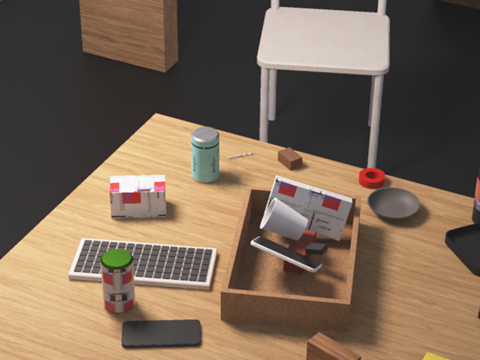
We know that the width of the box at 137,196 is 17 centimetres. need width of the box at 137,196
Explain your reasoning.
Real size = 17.0 cm (your figure)
So the width is 17.0 cm.
